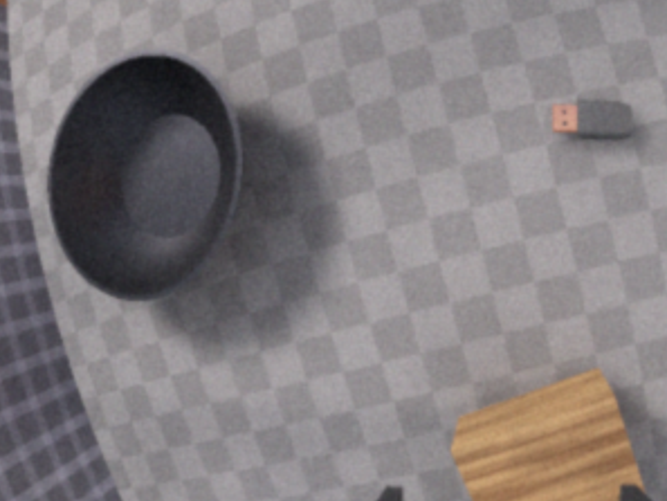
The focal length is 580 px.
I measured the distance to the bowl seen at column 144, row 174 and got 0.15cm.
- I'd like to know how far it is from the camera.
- Roughly 31.5cm. The 0.15cm figure must have the wrong number or unit.
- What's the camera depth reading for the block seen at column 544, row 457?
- 22.2cm
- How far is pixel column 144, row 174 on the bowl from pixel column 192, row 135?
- 3.6cm
